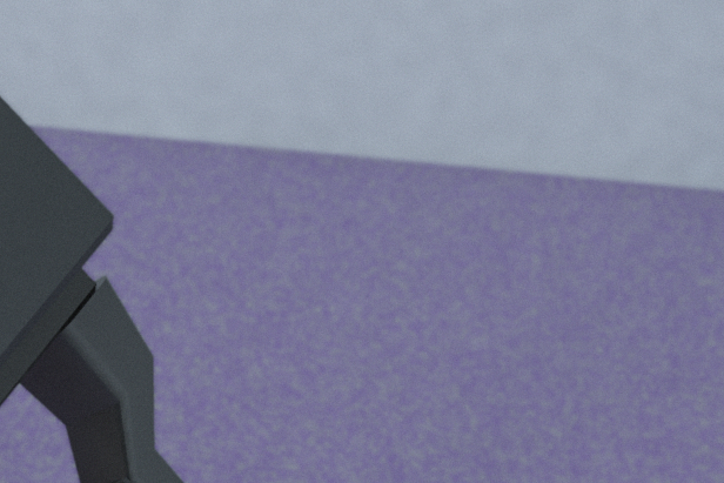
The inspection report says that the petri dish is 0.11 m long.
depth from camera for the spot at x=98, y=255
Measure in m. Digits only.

2.435

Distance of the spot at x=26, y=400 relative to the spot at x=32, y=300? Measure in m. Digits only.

1.893

